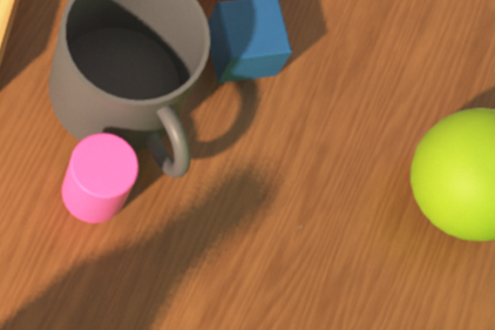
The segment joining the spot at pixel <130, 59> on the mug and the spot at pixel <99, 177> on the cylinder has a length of 11.7cm.
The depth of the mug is 80.5cm.
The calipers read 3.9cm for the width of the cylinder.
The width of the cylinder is 3.9cm.
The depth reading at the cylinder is 71.8cm.
